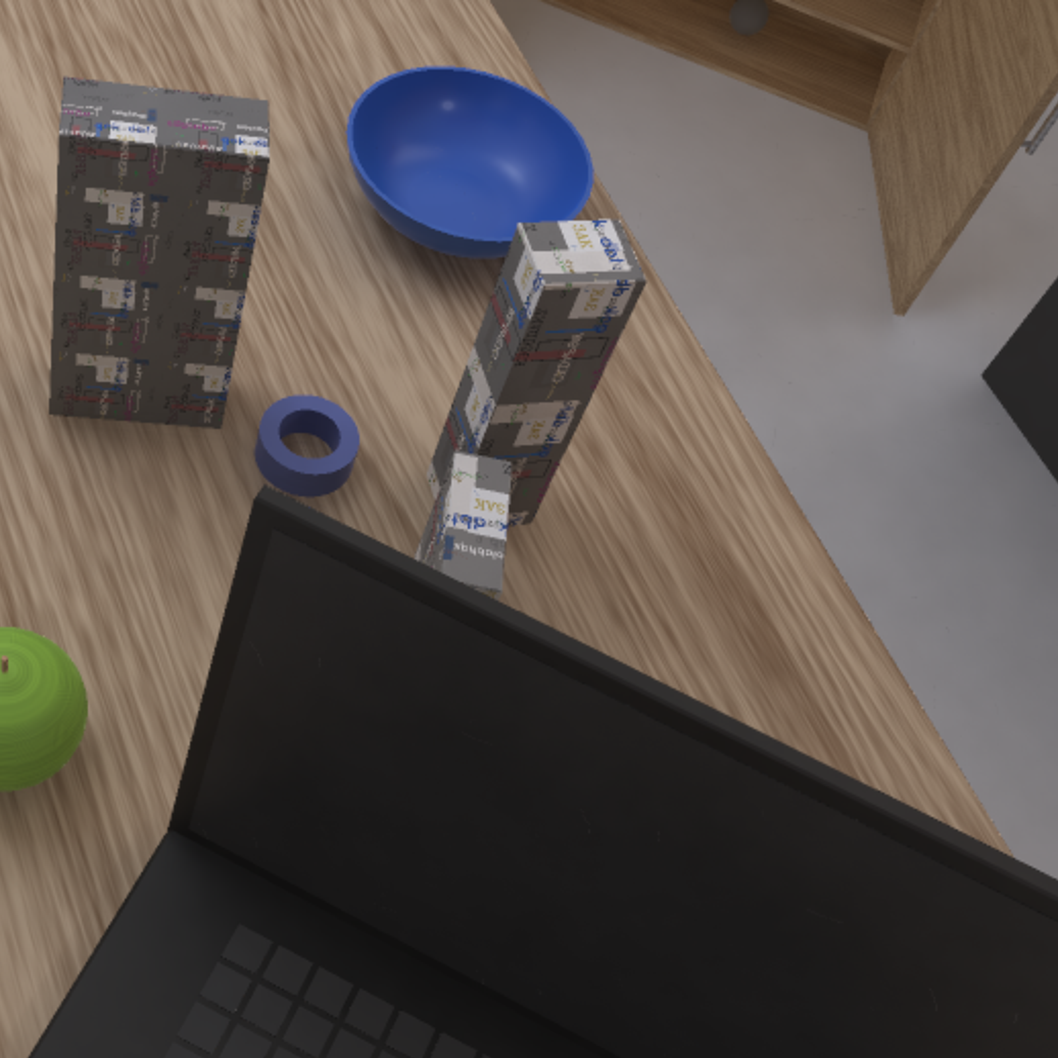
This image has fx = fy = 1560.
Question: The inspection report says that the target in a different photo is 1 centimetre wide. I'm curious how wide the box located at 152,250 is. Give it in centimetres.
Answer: 8.7 centimetres

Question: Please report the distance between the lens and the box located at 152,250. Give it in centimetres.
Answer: 70.2 centimetres

